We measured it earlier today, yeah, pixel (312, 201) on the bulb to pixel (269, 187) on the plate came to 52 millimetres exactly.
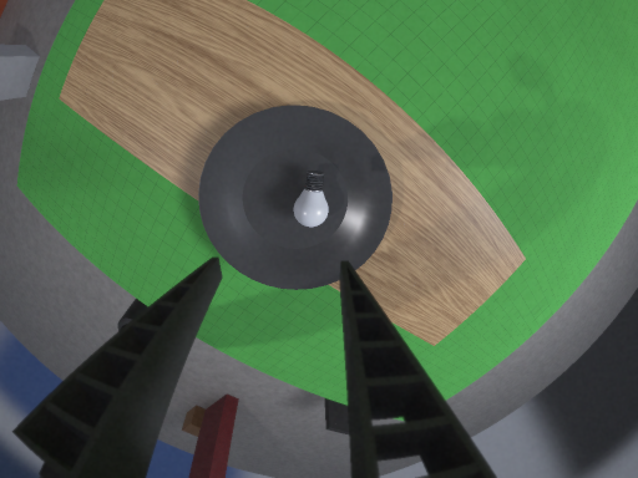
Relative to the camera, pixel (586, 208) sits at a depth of 280 millimetres.
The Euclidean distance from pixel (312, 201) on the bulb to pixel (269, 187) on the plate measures 52 millimetres.
